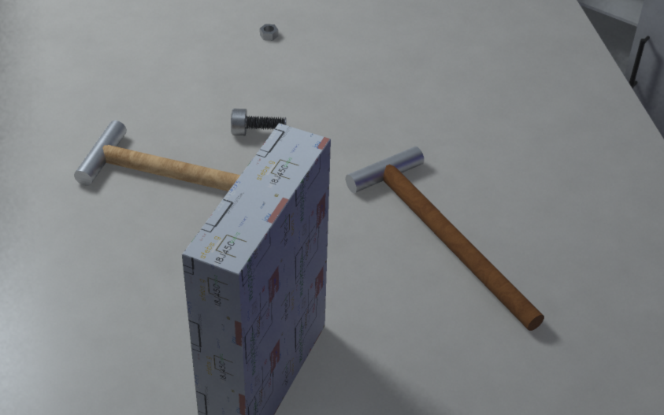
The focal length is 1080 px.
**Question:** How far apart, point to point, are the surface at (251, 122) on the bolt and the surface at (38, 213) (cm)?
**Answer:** 31.8 cm.

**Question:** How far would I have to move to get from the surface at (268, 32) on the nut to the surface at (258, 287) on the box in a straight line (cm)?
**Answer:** 75.7 cm.

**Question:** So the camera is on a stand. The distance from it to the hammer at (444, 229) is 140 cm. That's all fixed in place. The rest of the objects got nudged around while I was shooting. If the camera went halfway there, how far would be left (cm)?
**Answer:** 70 cm.

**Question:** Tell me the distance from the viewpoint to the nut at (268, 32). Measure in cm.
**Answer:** 171.9 cm.

